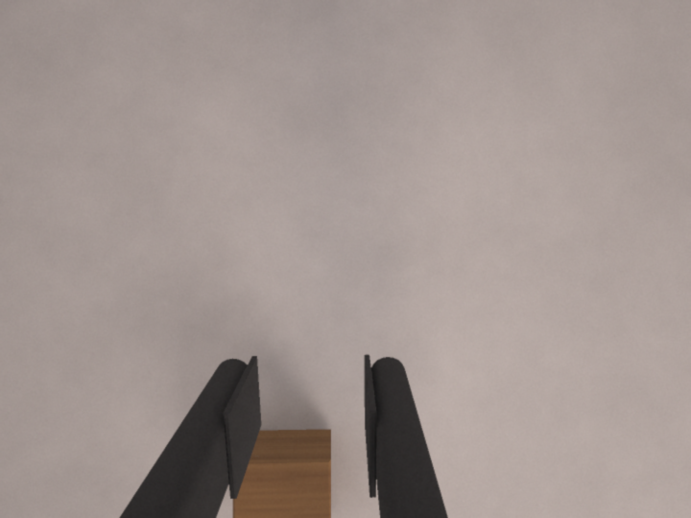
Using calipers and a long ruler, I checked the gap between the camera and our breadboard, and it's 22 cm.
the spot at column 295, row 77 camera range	26.7 cm.
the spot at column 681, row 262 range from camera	26.7 cm.
